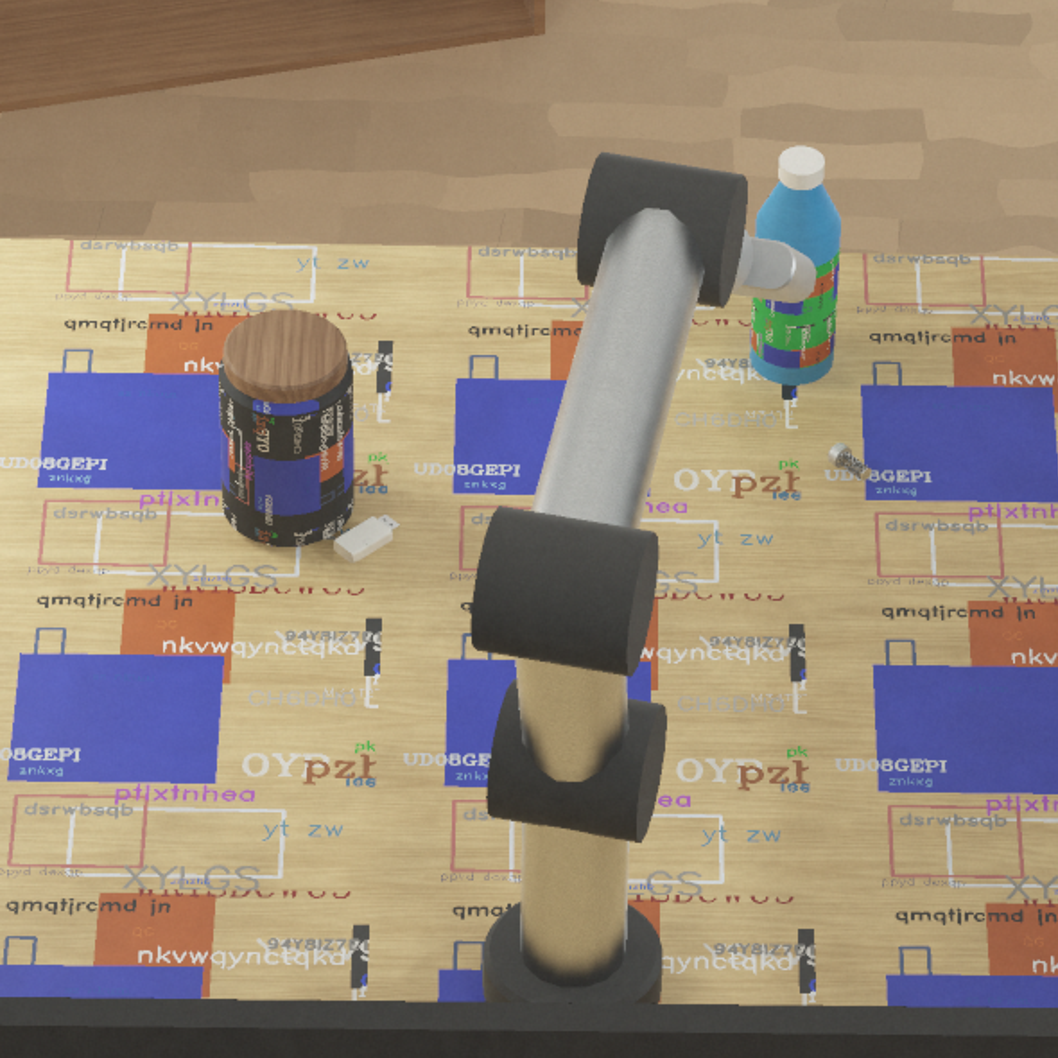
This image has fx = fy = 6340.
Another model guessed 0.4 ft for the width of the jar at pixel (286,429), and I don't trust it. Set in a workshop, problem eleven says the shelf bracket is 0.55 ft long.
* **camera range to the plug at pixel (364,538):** 13.5 ft
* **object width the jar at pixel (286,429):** 0.3 ft
